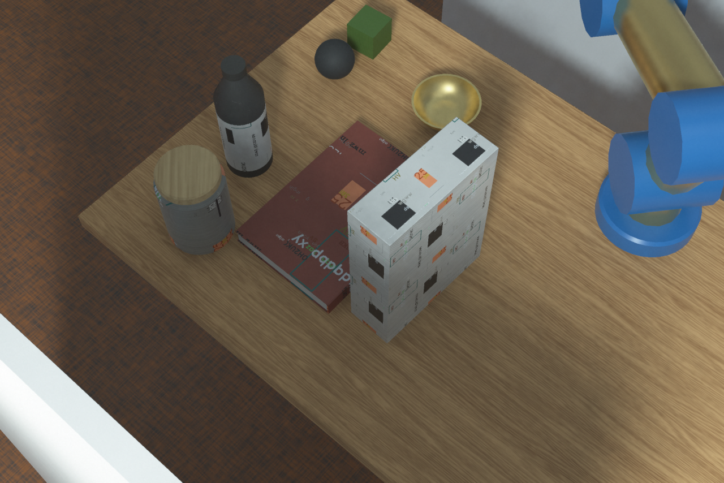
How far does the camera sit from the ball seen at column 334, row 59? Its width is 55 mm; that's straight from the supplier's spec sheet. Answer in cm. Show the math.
Physical size = 5.5 cm (as stated)
Opposite edges: (314, 59), (354, 59)
Size in the image = 354 - 314 = 40 px
Focal length: about 1040 px
Distance = focal length * physical size / size in the image = 1040 * 5.5 / 40 = 143.0 cm
